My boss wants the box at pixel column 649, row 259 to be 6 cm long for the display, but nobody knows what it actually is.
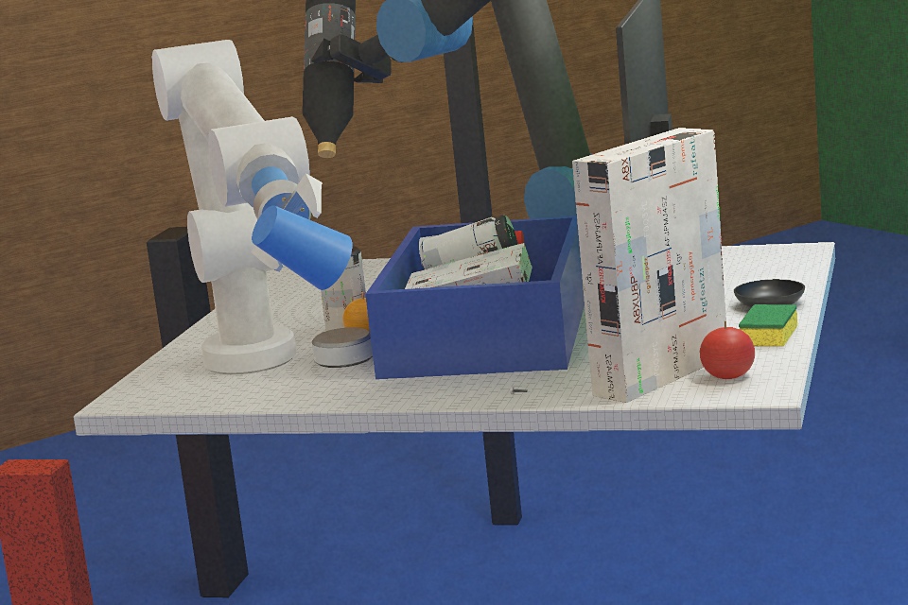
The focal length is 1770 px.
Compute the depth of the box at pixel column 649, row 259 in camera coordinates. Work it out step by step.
True span ≈ 31.1 cm
Edges: (642, 139), (663, 385)
Span in the image = √((663 - 642)² + (385 - 139)²) = 247 px
Depth = focal length · true span / span in the image = 1770 · 31.1 / 247 = 222.9 cm
